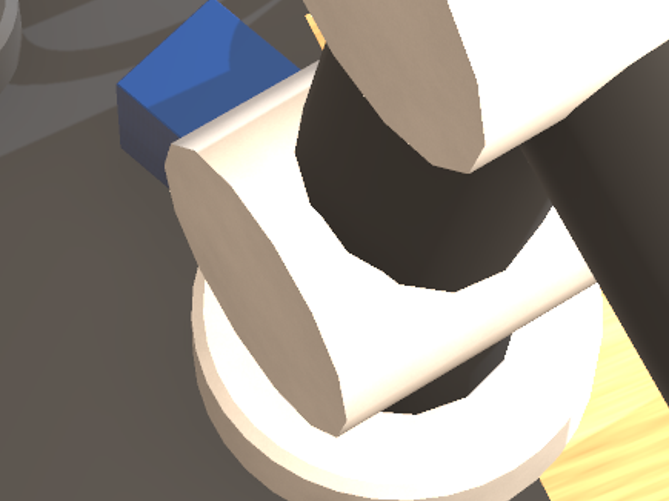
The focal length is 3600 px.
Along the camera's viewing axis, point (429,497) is 1192 mm out.
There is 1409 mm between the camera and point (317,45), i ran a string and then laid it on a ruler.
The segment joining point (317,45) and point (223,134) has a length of 211 mm.
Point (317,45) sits 1409 mm from the camera.
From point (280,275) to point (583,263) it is 109 mm.
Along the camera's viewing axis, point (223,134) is 1204 mm out.
